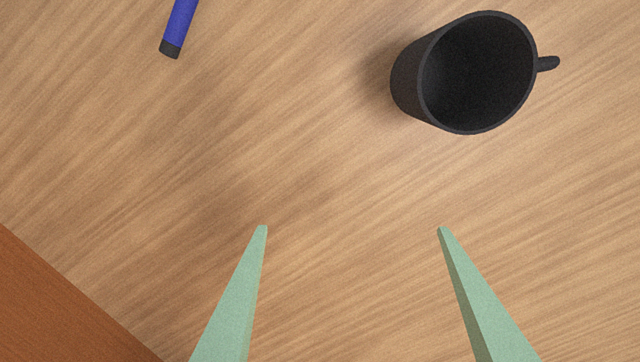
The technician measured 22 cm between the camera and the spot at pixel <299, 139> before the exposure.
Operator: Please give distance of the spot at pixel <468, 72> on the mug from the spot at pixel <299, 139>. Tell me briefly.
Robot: Straight line: 13 cm.
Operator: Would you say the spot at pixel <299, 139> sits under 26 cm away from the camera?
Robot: yes
